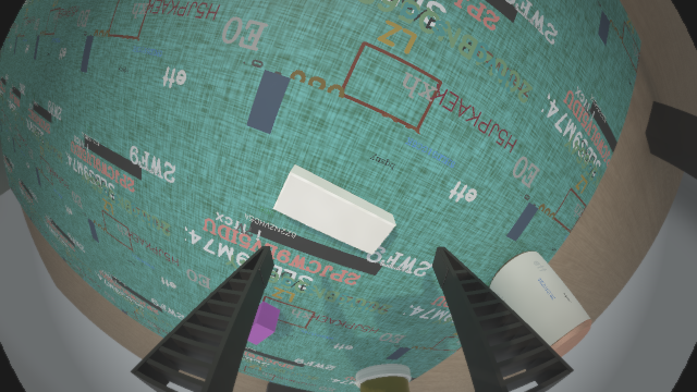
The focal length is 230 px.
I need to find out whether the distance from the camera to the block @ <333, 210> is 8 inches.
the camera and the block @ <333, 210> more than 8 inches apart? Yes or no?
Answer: no
